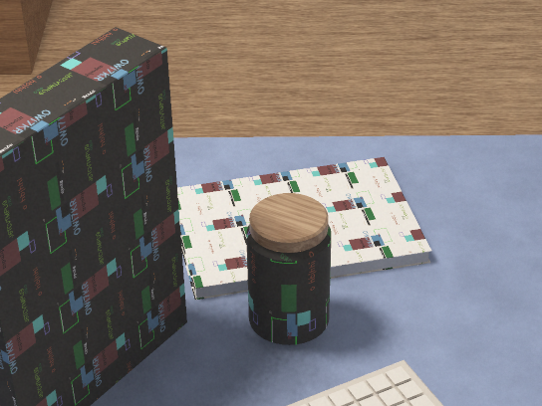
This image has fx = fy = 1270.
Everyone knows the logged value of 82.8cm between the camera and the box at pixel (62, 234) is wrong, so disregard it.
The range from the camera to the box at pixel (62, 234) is 97.1cm.
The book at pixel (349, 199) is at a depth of 129.4cm.
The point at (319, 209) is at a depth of 110.4cm.
